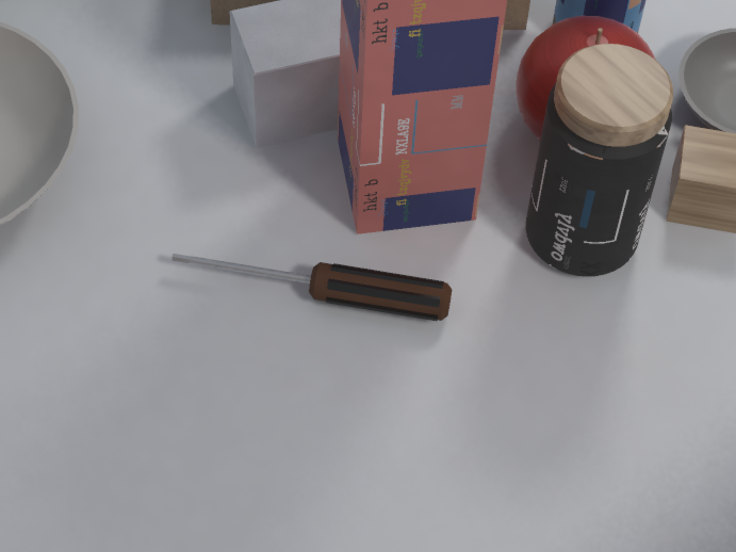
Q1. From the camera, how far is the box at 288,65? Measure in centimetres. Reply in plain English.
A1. Approximately 91.4cm.

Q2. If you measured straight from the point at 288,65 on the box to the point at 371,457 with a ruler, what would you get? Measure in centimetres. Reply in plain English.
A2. Estimated: 22cm.

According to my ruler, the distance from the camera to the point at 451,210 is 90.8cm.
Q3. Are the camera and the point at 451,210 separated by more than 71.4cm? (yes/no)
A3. yes

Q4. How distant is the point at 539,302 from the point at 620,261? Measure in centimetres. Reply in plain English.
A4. 4.8cm

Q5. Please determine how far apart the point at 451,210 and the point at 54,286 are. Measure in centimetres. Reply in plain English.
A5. Straight line: 21.6cm.

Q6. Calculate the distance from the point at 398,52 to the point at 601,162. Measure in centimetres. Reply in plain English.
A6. Straight line: 11.3cm.

